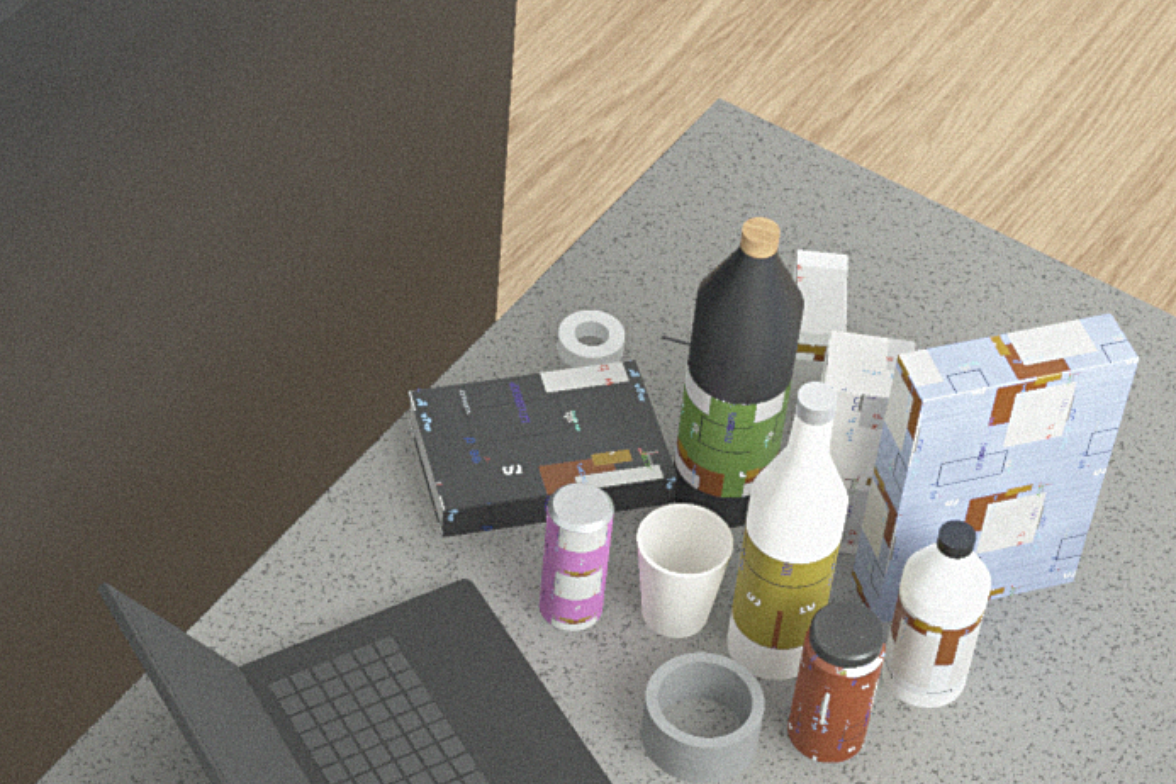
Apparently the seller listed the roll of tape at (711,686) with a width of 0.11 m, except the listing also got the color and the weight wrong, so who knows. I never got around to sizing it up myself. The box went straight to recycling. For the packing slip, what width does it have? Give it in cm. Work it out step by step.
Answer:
Depth ≈ 238.3 cm
Opposite edges: (643, 707), (760, 729)
Size in the image = √((760 − 643)² + (729 − 707)²) = 119 px
Focal length ≈ 3010 px
Real size = depth × size in the image ÷ focal length = 238.3 × 119 ÷ 3010 = 9.4 cm
